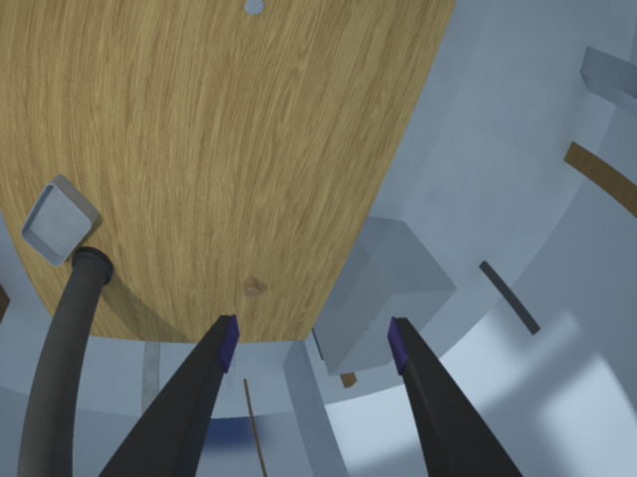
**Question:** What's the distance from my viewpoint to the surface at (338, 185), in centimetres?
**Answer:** 43.4

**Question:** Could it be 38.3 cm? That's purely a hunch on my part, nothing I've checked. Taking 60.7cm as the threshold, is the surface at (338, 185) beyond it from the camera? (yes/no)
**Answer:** No

